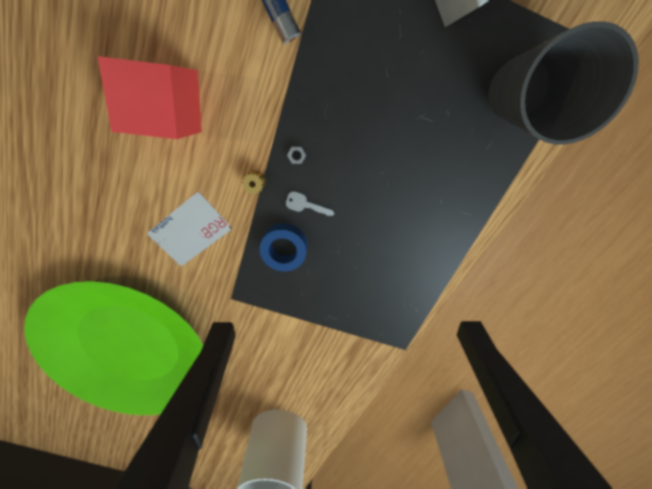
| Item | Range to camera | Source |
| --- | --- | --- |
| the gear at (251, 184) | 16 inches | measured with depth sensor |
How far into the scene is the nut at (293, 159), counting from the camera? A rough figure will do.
16 inches

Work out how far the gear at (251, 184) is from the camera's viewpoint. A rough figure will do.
16 inches

